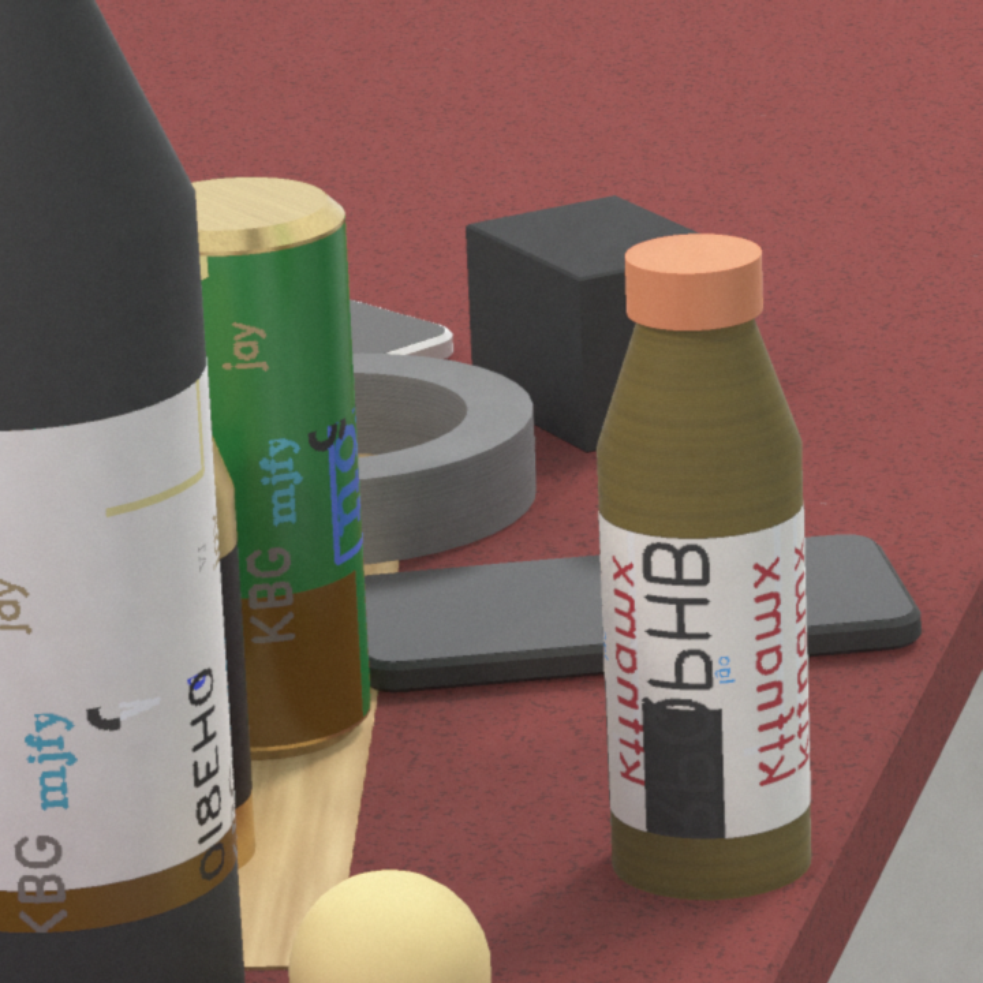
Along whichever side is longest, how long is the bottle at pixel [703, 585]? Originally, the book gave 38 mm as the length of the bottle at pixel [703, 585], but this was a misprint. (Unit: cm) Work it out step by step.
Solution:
Distance ≈ 122.6 cm
Edges: (693, 235), (711, 898)
Size in the image = √((711 − 693)² + (898 − 235)²) = 663 px
Focal length ≈ 5490 px
Real size = distance × size in the image / focal length = 122.6 × 663 / 5490 = 14.8 cm
